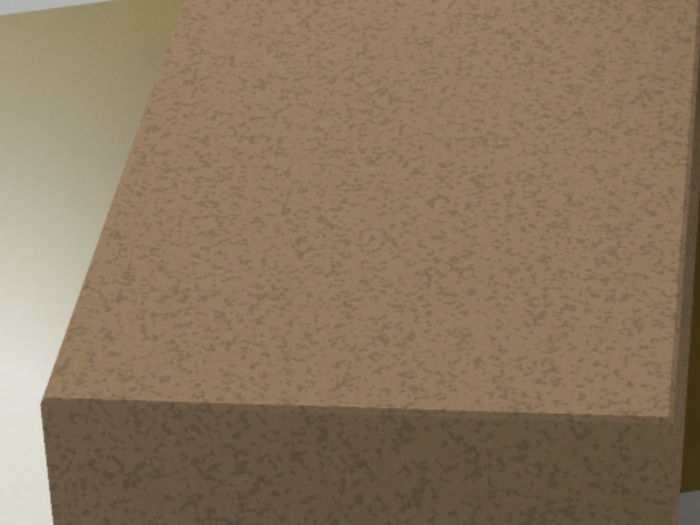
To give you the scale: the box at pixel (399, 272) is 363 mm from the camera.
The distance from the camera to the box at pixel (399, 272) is 363 mm.
